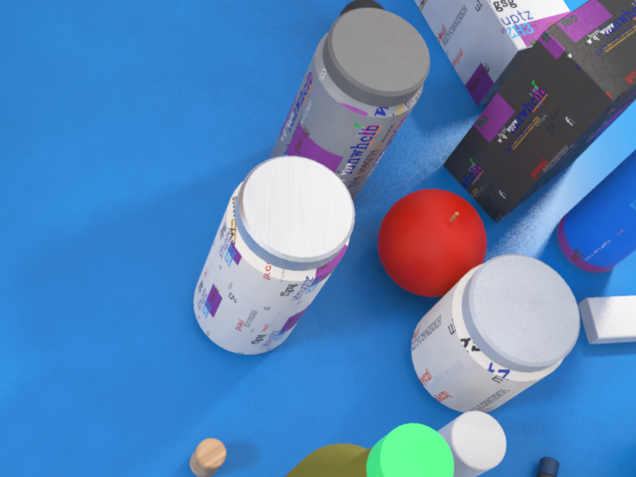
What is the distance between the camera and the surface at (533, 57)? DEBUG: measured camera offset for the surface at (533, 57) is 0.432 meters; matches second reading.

Depth: 0.432 meters.

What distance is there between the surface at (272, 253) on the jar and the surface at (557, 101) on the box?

It comes to 0.167 meters.

